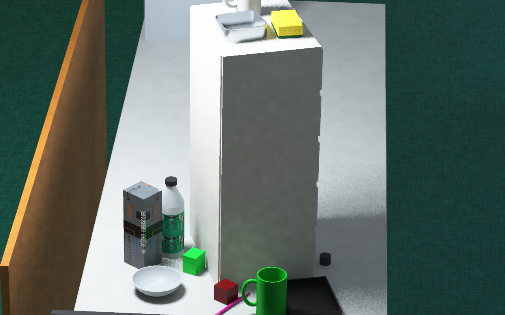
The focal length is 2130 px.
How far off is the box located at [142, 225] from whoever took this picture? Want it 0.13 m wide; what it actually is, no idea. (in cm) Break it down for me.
Actual size ≈ 9.5 cm
Endpoints: (123, 225), (161, 225)
Size in the image = 161 − 123 = 38 px
Depth = focal length × actual size / size in the image = 2130 × 9.5 / 38 = 532.5 cm
